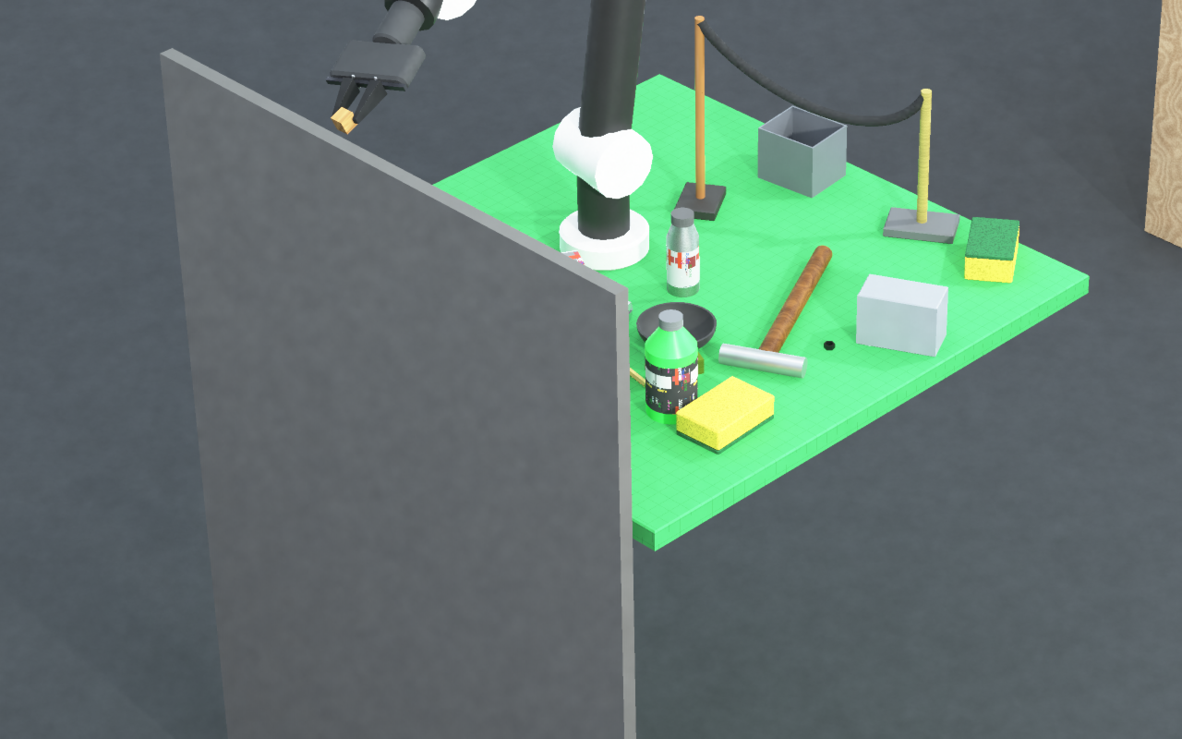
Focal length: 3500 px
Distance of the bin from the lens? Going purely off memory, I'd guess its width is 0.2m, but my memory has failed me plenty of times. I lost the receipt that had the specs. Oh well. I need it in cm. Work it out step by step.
Actual size ≈ 12.9 cm
Edge pixels: (758, 135), (845, 167)
Size in the image = √((845 - 758)² + (167 - 135)²) = 93 px
Depth = focal length × actual size / size in the image = 3500 × 12.9 / 93 = 485.5 cm
